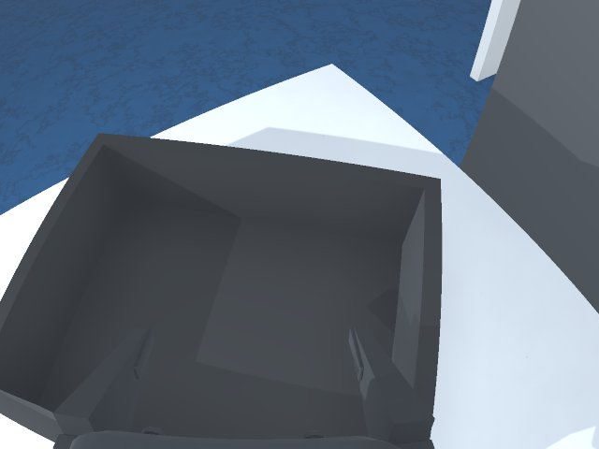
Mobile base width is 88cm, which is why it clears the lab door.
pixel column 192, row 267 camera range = 20.6cm
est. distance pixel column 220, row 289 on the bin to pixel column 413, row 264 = 9.4cm
